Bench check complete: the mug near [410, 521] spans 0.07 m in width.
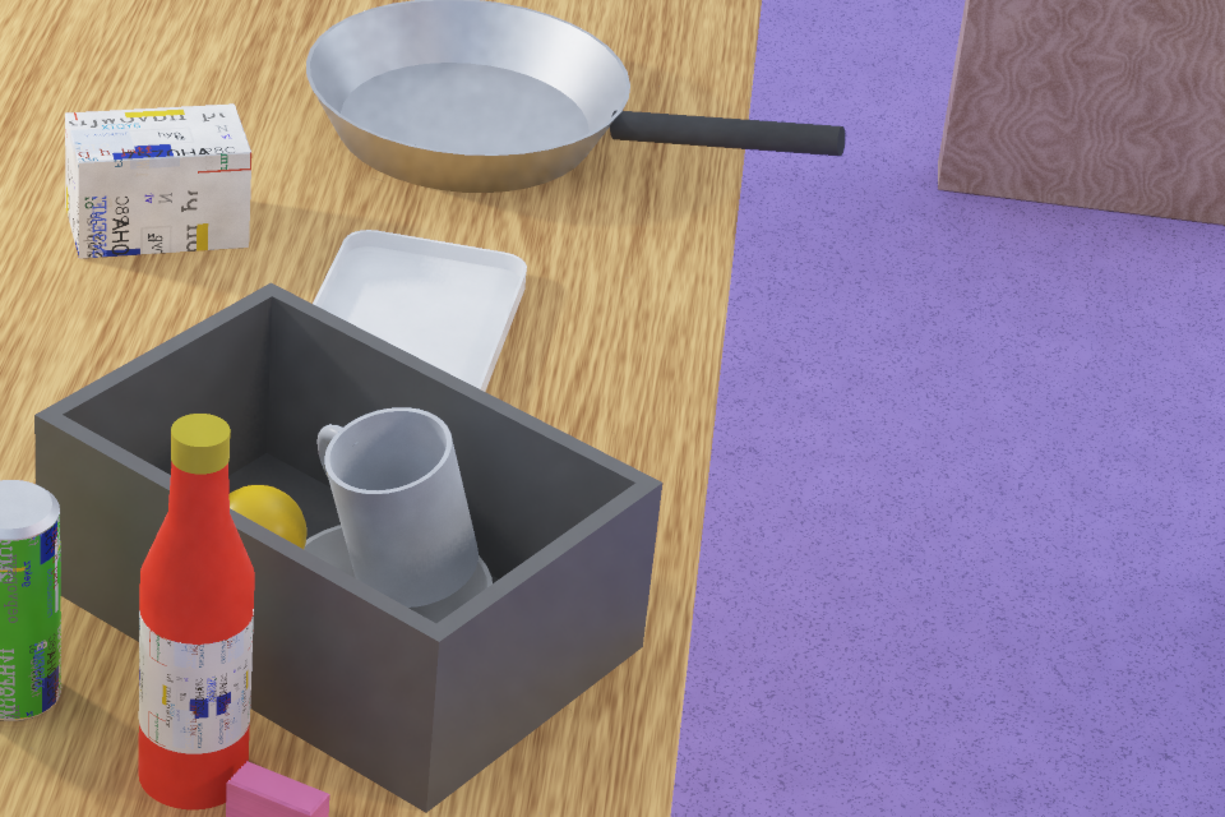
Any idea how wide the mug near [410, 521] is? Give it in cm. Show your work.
Physical span ≈ 7.0 cm (as stated)
There's nothing to calculate: the width is 7.0 cm.
